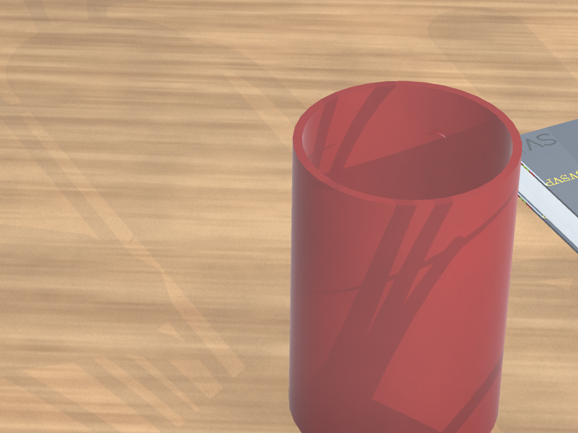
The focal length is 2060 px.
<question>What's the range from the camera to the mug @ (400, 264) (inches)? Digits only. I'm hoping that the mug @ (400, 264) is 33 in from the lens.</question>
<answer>25</answer>
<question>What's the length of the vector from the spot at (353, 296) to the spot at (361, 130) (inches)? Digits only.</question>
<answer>3</answer>
